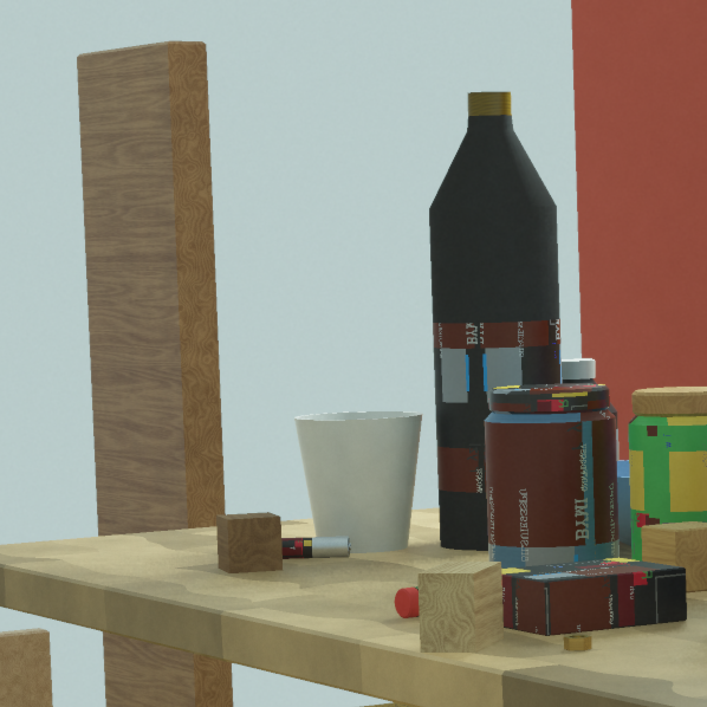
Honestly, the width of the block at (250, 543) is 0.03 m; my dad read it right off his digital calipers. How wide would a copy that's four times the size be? 0.12 m
